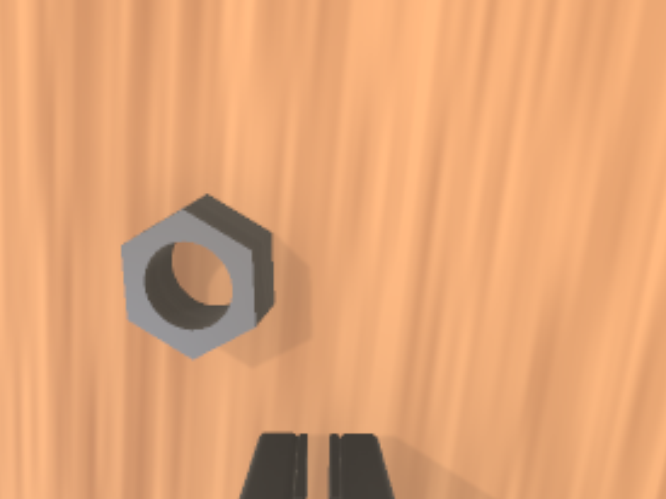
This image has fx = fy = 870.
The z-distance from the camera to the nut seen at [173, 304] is 107 millimeters.
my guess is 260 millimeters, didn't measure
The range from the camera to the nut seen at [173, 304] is 107 millimeters.
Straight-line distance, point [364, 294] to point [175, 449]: 35 millimeters.
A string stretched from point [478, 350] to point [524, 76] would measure 33 millimeters.
